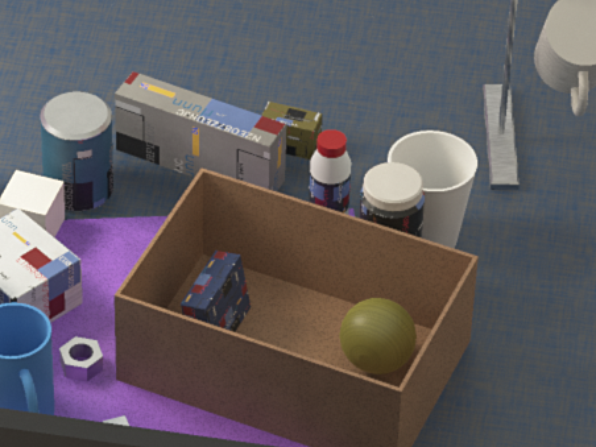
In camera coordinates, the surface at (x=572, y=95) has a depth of 3.15 m.
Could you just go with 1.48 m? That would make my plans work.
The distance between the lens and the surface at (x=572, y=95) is 3.15 m.
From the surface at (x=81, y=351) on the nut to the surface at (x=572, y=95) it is 0.59 m.
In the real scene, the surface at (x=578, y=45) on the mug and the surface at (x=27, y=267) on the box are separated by 0.61 m, point to point.
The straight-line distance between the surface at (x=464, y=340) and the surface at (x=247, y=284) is 0.24 m.
